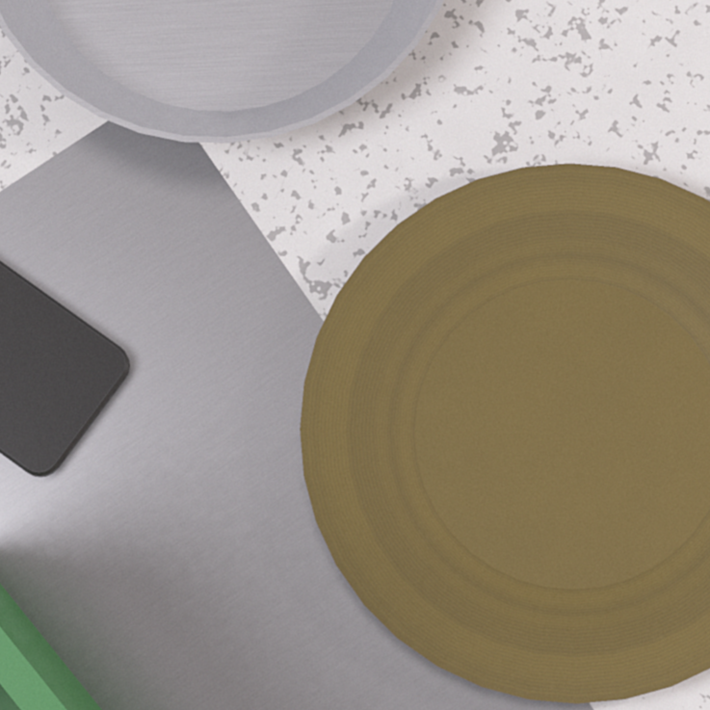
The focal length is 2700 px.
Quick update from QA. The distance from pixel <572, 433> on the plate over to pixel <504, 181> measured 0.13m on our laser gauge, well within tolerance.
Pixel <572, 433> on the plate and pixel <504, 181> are 0.13m apart.
